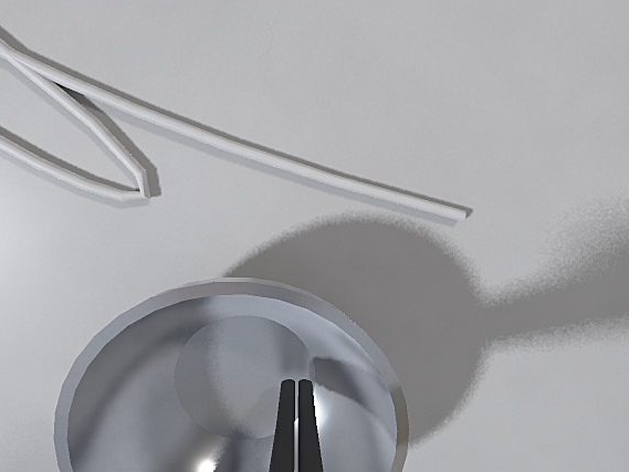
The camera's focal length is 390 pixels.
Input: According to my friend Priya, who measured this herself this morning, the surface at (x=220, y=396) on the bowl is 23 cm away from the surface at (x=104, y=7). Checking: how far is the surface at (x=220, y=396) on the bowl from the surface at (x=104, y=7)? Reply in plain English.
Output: Using the given value, 23 cm.
